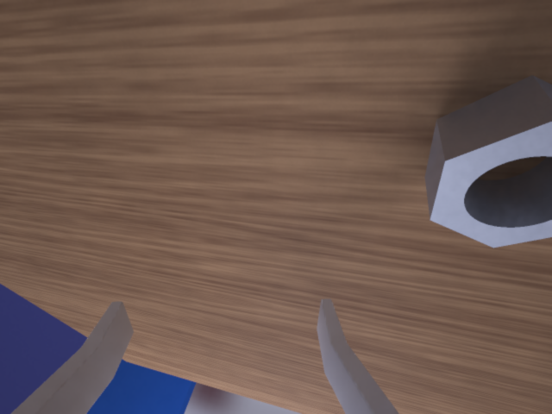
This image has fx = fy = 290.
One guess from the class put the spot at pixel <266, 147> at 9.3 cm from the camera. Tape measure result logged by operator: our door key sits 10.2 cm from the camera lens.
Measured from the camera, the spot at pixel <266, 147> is 11 cm away.
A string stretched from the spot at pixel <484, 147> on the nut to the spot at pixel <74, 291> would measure 40.1 cm.
